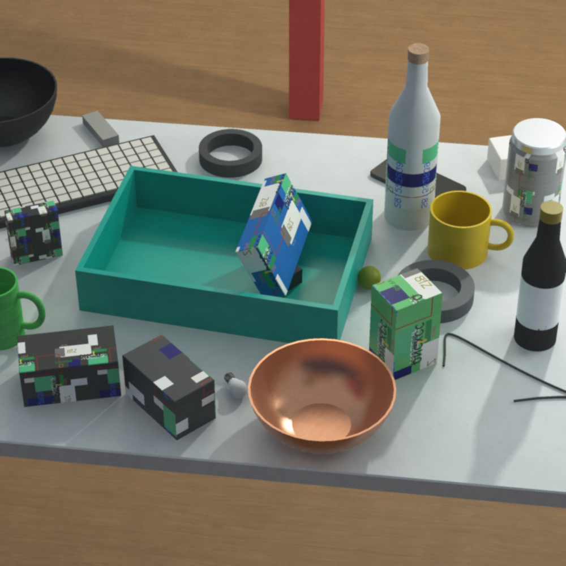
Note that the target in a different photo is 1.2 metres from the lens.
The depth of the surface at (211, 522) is 2.9 metres.
